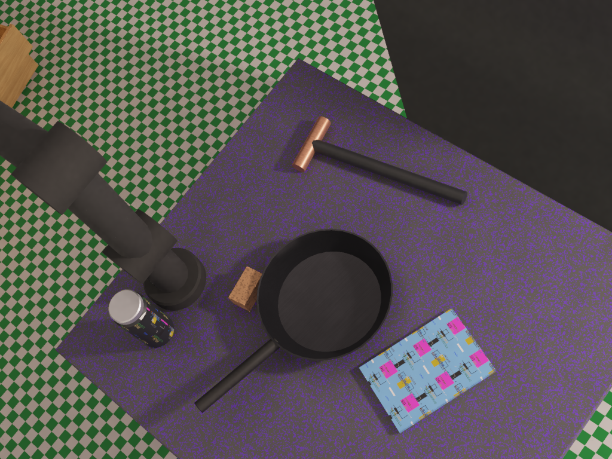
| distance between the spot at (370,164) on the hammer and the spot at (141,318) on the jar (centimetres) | 49.6 |
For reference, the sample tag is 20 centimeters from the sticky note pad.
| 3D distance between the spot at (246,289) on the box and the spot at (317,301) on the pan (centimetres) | 12.7 |
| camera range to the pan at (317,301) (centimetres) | 157.7 |
